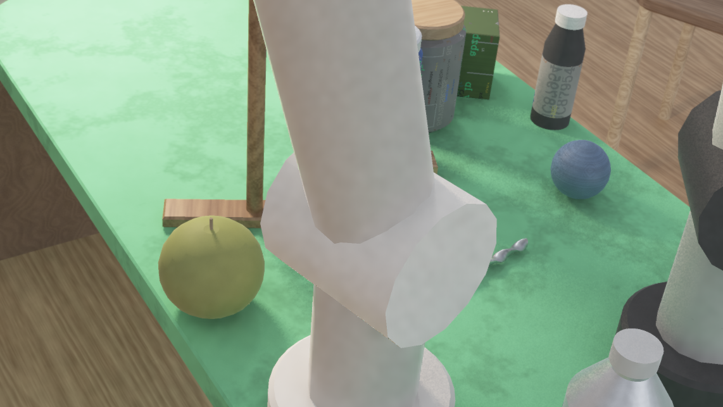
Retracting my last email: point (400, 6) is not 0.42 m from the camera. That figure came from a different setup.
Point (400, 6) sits 0.533 m from the camera.
